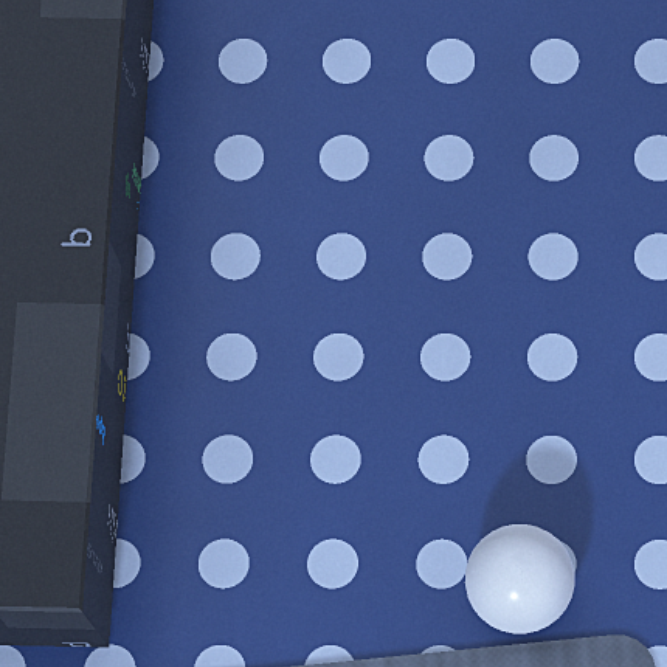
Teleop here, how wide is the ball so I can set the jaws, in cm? 2.4 centimeters
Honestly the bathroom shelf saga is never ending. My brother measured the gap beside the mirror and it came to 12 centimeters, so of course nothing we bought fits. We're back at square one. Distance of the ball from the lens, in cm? 64.5 centimeters
